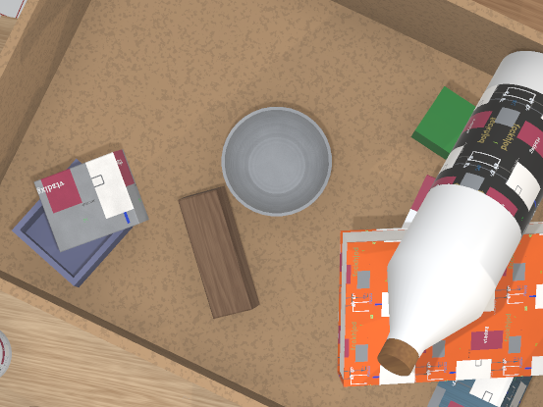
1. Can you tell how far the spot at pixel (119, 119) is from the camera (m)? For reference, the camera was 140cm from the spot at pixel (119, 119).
1.4 meters.
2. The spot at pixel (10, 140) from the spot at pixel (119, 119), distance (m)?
~0.1 meters.
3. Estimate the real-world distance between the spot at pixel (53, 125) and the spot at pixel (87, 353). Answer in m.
~0.19 meters.
